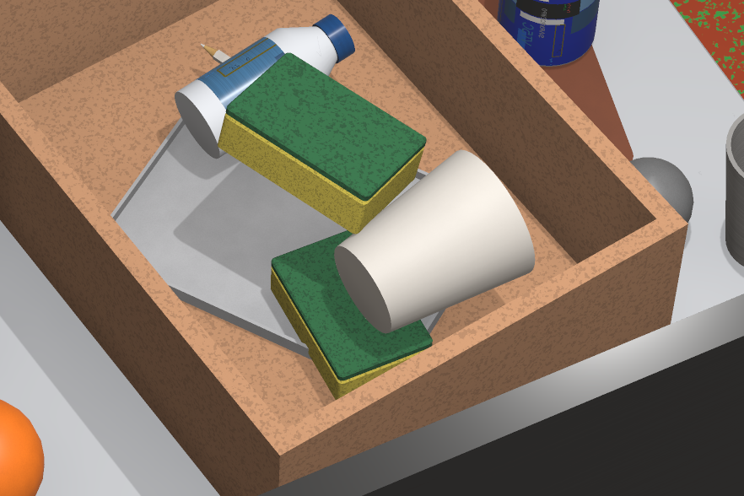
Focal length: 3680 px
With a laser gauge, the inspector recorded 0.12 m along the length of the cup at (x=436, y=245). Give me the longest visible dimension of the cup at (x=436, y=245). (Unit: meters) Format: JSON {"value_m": 0.12}
